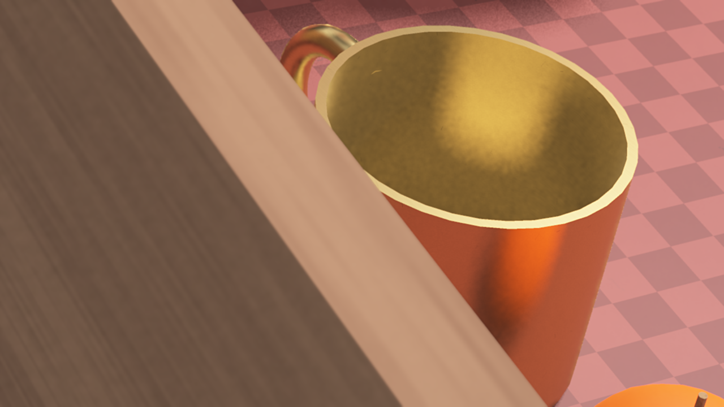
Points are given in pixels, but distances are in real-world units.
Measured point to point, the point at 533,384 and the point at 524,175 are 7.5 centimetres apart.
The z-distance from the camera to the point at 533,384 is 65.2 centimetres.
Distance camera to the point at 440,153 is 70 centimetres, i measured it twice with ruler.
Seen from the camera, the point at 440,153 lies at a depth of 70 centimetres.
